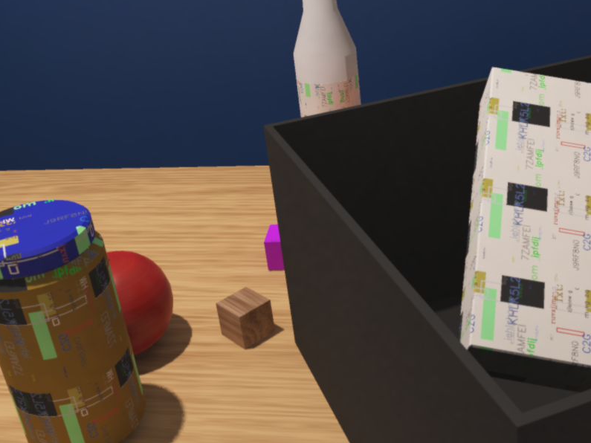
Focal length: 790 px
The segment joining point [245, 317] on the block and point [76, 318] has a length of 0.145 m.
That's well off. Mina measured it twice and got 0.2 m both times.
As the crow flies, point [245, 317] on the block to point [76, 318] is 0.2 m.
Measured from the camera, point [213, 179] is 1.174 m away.
